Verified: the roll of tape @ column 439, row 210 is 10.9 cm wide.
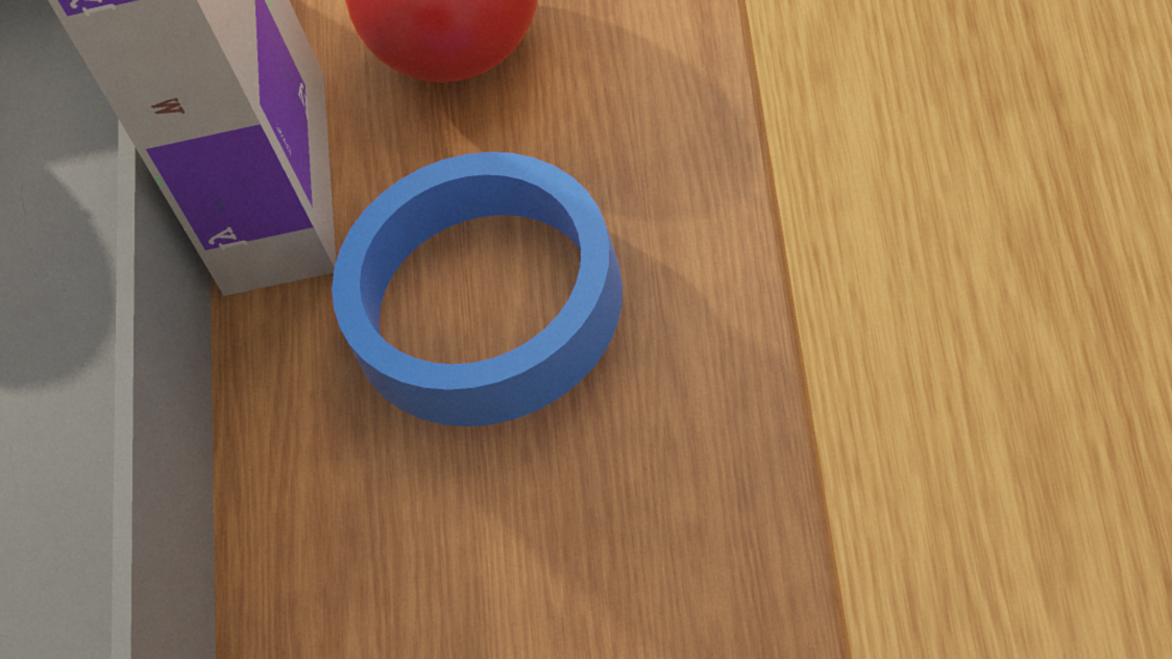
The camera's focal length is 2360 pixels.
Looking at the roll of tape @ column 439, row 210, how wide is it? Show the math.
Real size = 10.9 cm (your figure)
So the width is 10.9 cm.
